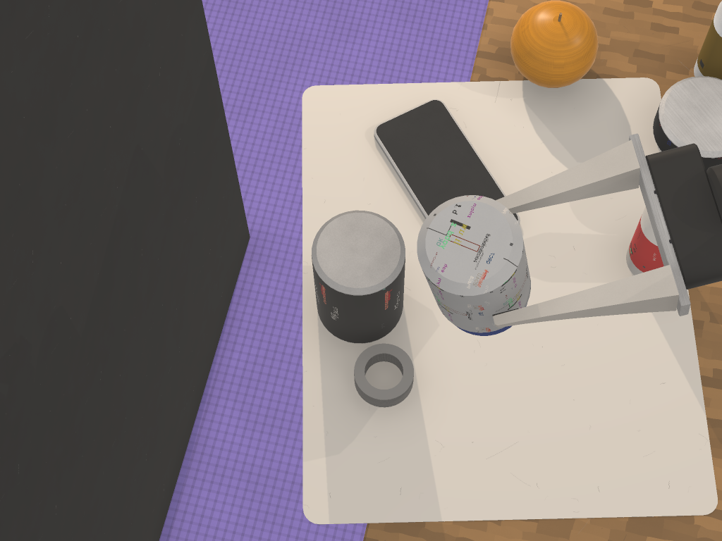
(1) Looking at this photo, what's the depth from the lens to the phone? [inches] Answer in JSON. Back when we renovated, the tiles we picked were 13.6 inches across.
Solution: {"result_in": 45.4}
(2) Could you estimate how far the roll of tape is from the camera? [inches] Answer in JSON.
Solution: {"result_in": 42}
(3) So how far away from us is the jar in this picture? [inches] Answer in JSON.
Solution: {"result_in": 30.1}
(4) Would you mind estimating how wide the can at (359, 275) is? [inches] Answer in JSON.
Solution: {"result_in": 2.8}
